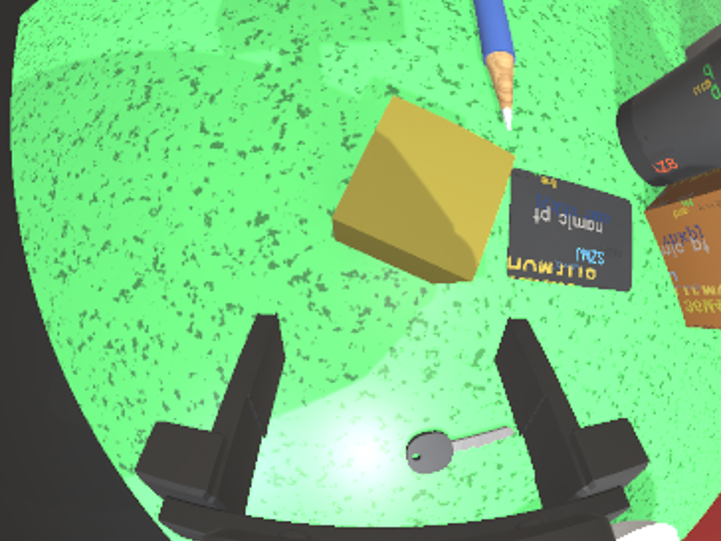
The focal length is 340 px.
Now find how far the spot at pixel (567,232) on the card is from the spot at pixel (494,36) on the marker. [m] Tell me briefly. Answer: It's about 0.107 meters.
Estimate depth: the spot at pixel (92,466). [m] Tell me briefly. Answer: 0.748 meters.
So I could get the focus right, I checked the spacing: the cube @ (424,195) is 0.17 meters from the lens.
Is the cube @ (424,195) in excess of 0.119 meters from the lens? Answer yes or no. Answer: Yes
